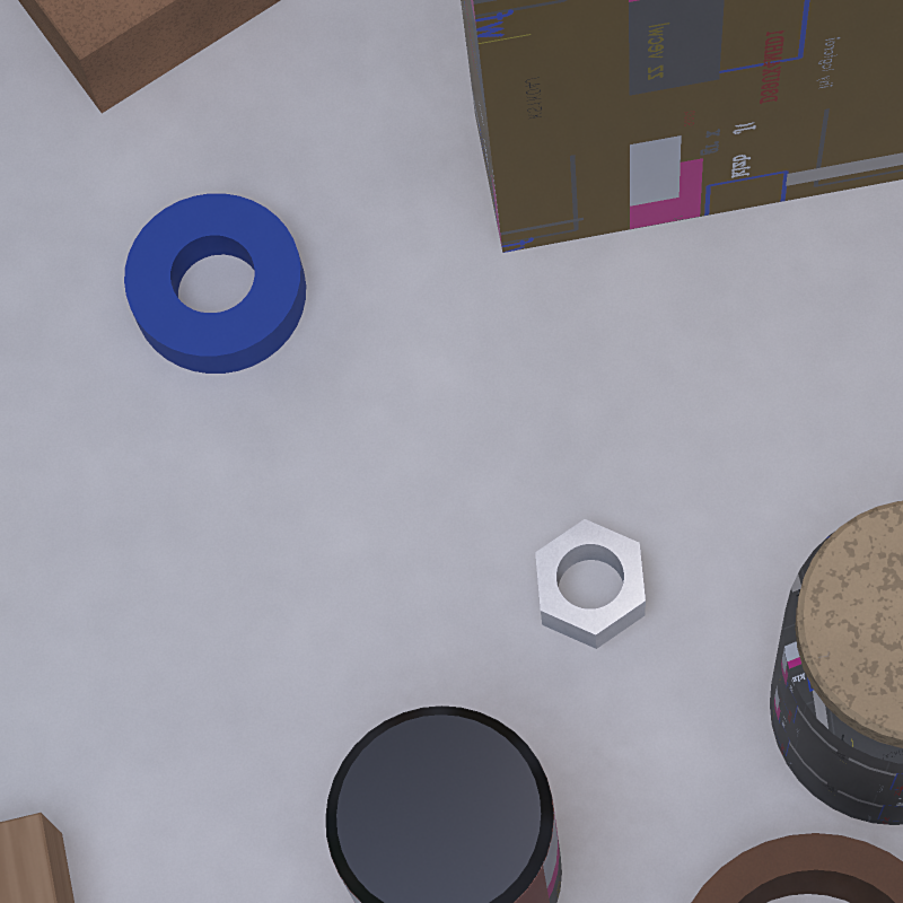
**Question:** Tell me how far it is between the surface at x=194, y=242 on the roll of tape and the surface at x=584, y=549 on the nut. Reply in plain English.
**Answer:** roughly 7.6 in

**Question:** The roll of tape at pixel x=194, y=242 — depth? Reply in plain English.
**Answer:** About 41.6 in.

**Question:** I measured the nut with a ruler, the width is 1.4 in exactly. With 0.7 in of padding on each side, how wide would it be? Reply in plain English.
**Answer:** Going by the figure you gave, it's 2.8 in.

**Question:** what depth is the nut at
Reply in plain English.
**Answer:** That's 37.6 in.

